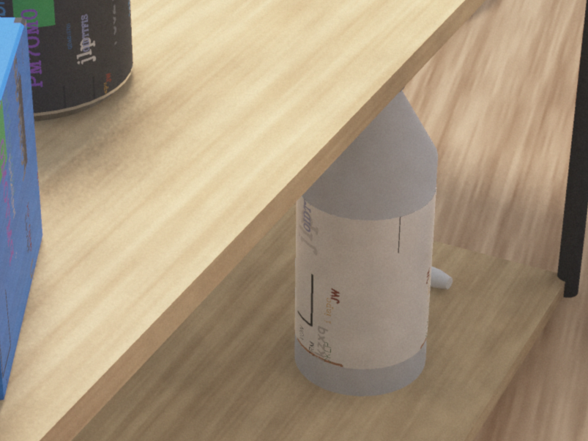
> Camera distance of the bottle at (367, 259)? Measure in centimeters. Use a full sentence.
Measured from the camera, the bottle at (367, 259) is 74.6 cm away.
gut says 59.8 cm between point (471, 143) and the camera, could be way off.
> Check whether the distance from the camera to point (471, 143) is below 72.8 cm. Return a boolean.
false
